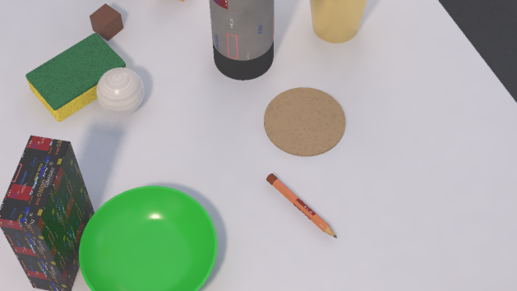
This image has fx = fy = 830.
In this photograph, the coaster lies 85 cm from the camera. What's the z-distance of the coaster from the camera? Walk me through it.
Depth = 85.0 cm (given)
No estimate is needed, so the answer is 85.0 cm.
